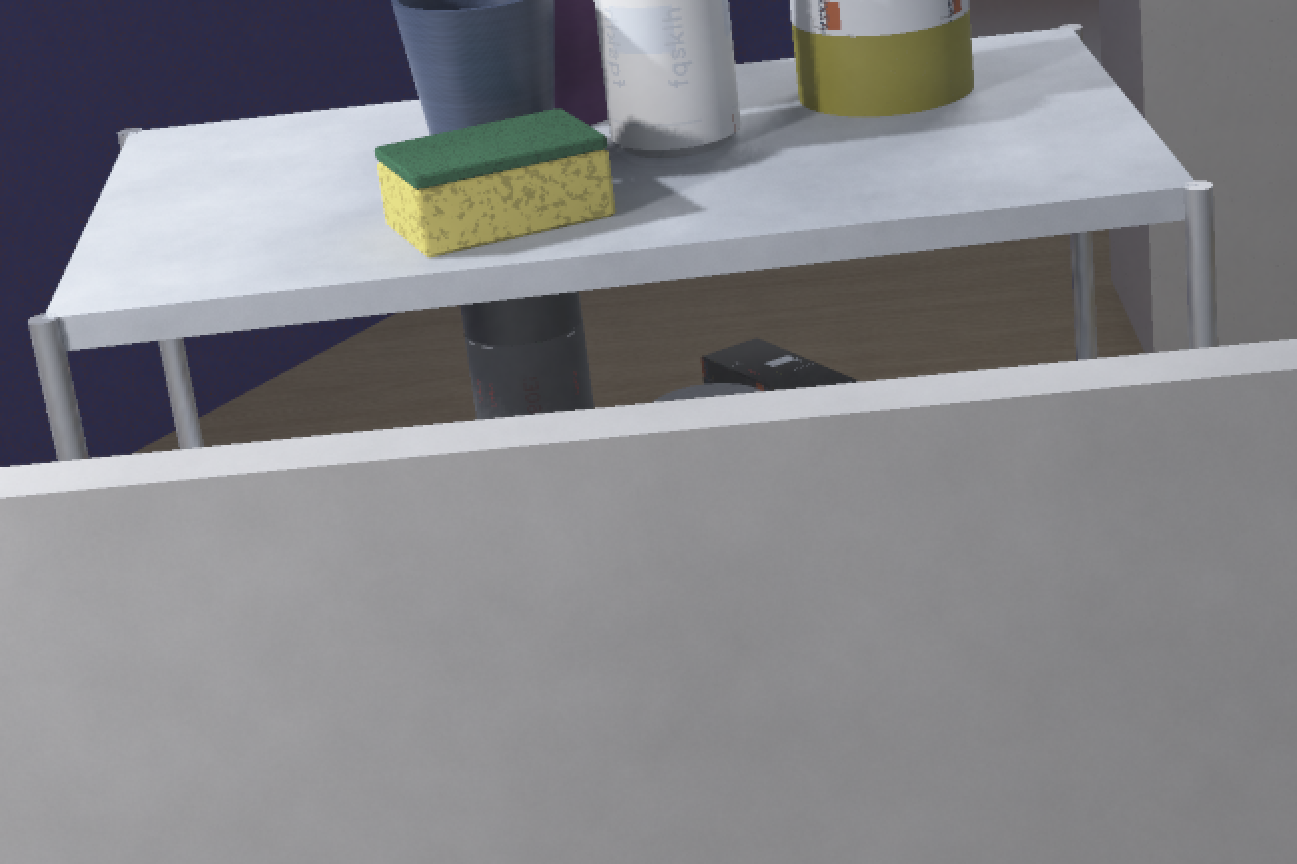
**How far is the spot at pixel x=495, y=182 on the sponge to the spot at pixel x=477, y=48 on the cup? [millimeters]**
approximately 83 millimetres

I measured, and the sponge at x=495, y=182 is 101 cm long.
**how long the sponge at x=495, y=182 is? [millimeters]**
I think there's been a mix-up: it looks like 101 millimetres, not 101 cm.

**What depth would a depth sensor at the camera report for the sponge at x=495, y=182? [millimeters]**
approximately 1158 millimetres

